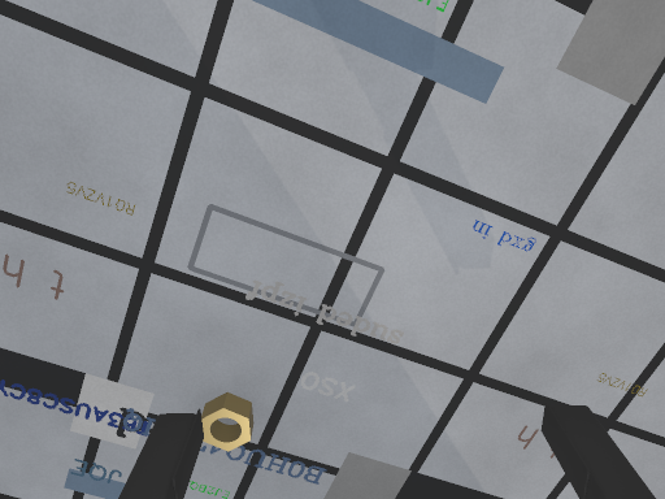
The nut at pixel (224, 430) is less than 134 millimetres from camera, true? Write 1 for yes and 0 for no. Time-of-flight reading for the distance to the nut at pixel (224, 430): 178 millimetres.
0.

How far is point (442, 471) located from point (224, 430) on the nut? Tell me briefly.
82 millimetres

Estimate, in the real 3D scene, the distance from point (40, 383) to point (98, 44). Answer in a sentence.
I get 113 millimetres.

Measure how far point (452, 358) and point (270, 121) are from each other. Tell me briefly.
97 millimetres

